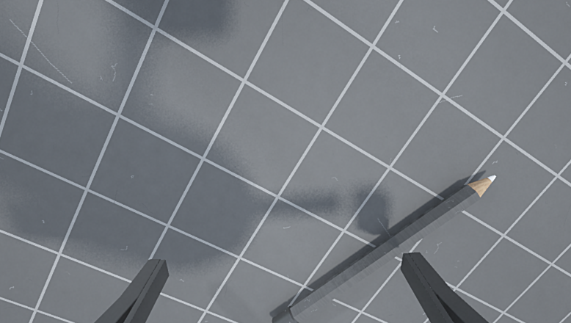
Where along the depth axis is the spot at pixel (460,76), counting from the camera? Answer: 11.9 cm.
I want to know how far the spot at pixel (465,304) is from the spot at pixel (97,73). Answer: 17 cm.
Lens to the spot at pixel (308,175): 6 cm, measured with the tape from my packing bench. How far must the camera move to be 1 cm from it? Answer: 5 cm.
